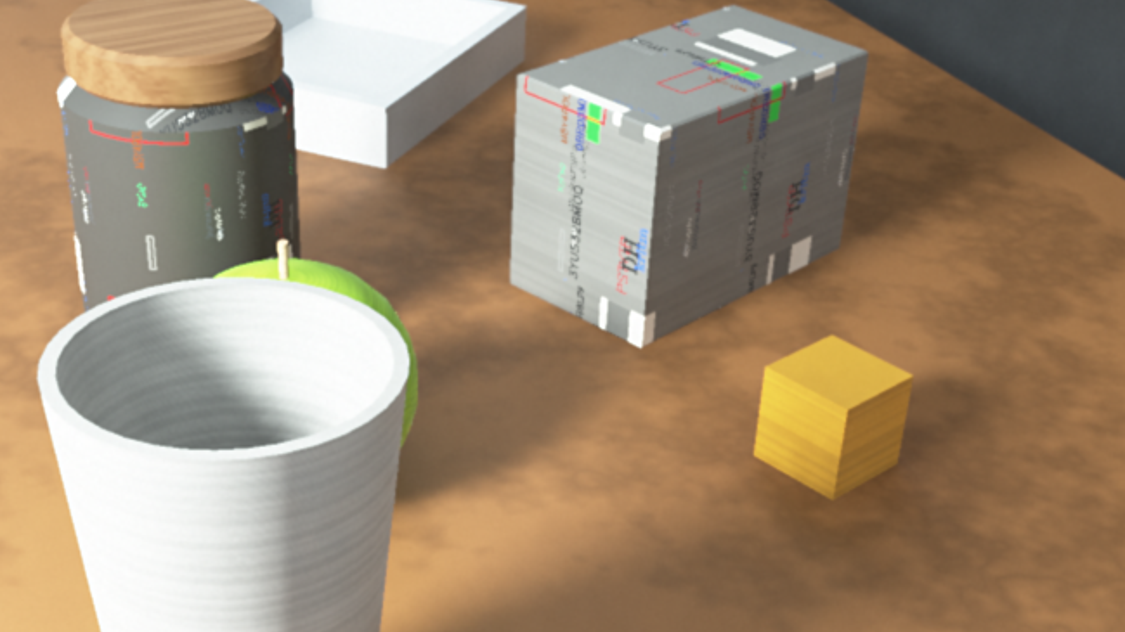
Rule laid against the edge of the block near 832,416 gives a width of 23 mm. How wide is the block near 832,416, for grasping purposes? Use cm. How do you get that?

Real size ≈ 2.3 cm, as given
So the width is 2.3 cm.
